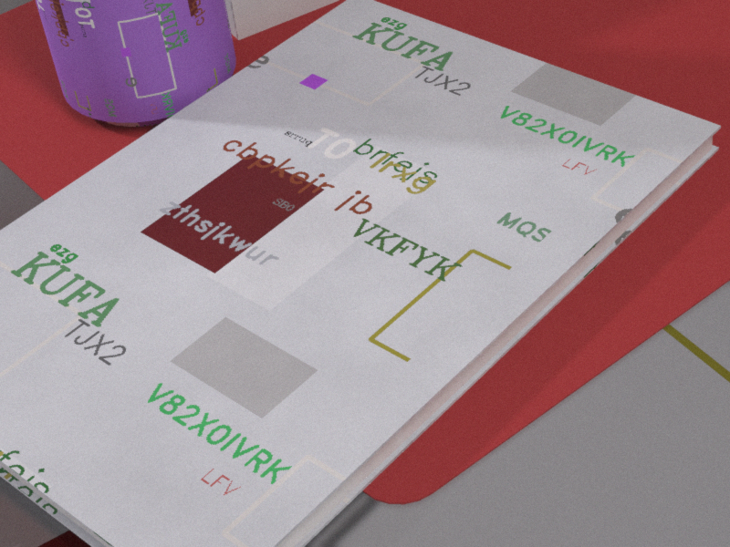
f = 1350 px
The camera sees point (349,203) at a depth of 43.4 centimeters.
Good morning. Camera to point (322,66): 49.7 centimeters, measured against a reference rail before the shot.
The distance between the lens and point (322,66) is 49.7 centimeters.
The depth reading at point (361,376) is 37.6 centimeters.
